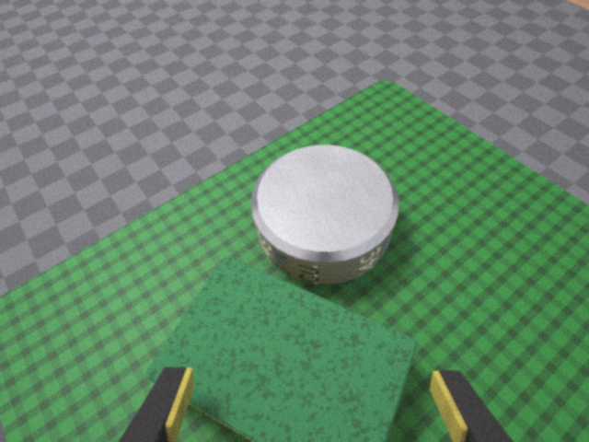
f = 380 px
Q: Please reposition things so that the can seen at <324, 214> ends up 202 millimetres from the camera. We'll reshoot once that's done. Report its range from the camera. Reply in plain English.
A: The camera is 209 millimetres from the can seen at <324, 214>.
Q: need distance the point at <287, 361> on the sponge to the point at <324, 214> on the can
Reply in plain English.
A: About 79 millimetres, straight-line.
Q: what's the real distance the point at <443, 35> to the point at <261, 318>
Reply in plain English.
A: About 333 millimetres apart.
